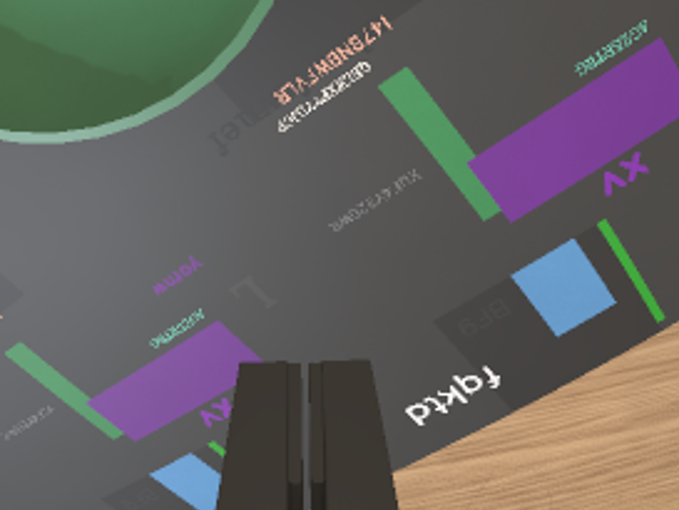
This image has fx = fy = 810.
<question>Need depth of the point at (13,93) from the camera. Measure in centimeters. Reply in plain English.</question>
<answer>The camera sees the point at (13,93) at a depth of 20 cm.</answer>
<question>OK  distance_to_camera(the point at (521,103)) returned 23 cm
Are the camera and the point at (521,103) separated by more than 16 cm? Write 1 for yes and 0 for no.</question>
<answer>1</answer>
